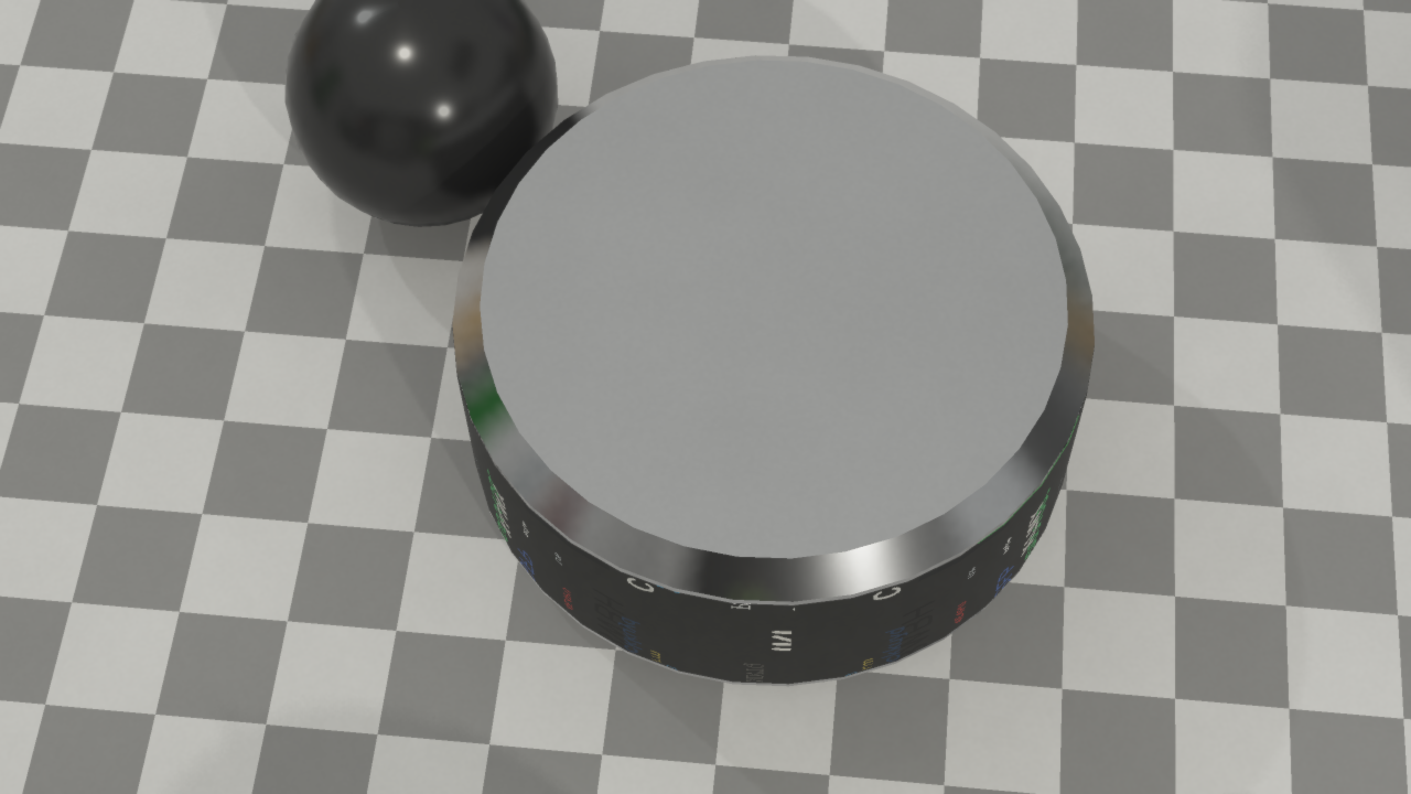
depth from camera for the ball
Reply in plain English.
The ball is at a depth of 314 millimetres.

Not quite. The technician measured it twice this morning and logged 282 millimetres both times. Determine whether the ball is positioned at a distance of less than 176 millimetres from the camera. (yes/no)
no

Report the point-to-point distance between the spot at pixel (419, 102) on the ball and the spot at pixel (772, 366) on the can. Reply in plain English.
The Euclidean distance from the spot at pixel (419, 102) on the ball to the spot at pixel (772, 366) on the can measures 58 millimetres.

